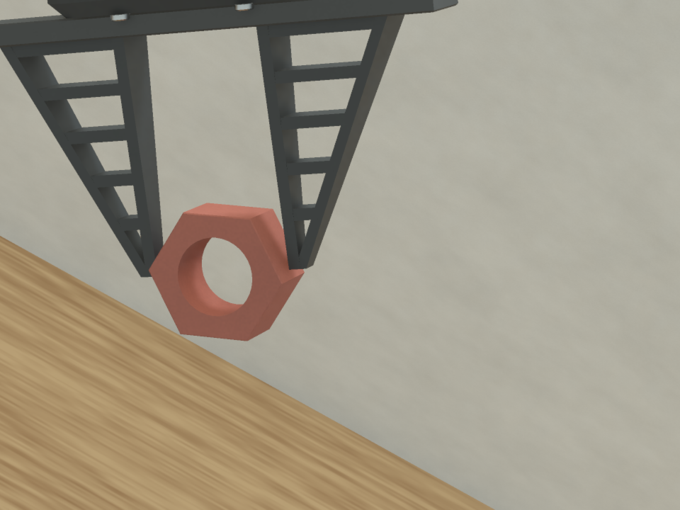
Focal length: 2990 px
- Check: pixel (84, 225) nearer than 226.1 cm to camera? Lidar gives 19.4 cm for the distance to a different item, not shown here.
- yes
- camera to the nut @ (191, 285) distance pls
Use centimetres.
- about 77.9 cm
